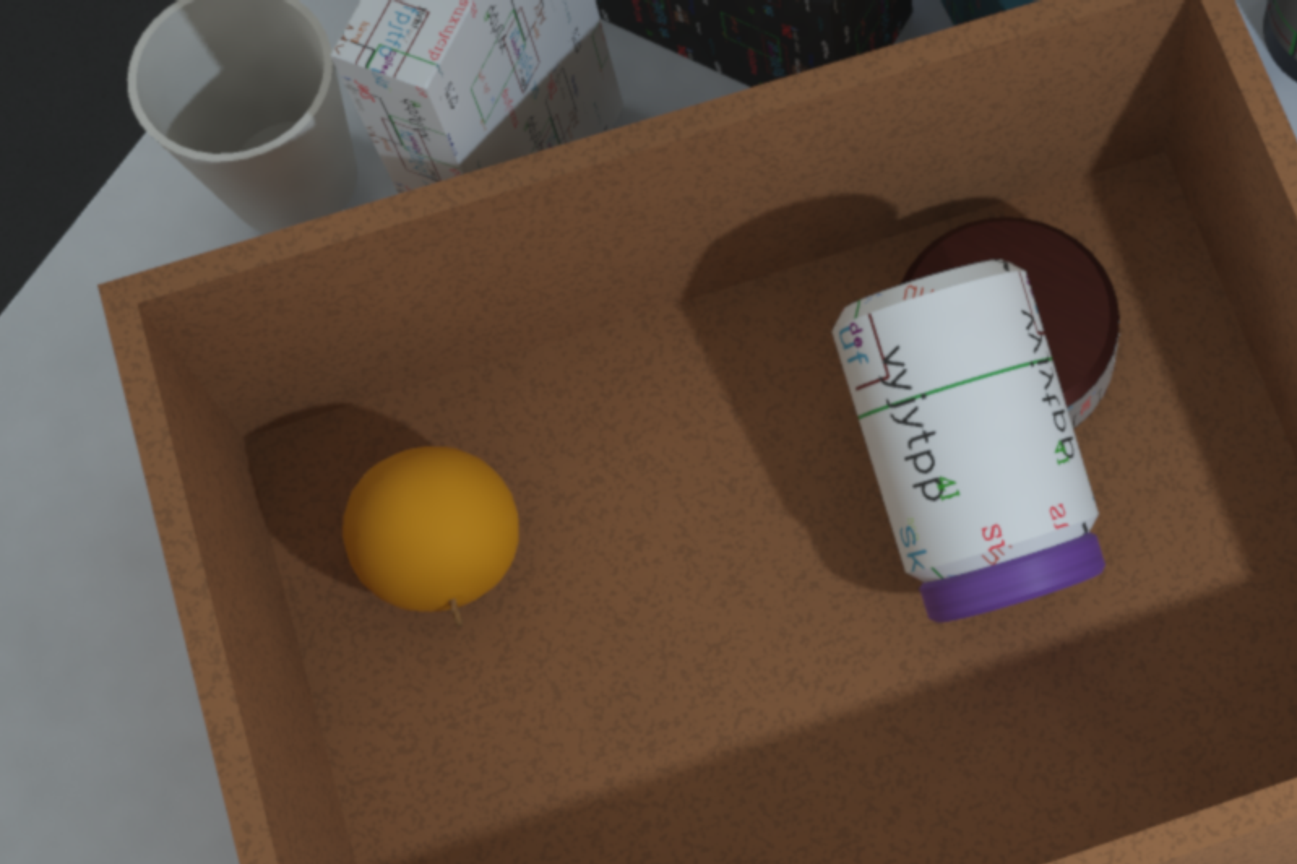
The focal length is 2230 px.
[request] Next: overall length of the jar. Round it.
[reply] about 11cm
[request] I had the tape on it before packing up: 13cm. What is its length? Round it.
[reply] 13cm
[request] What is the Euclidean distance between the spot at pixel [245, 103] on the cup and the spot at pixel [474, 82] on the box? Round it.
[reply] about 20cm
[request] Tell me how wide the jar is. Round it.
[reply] about 8cm
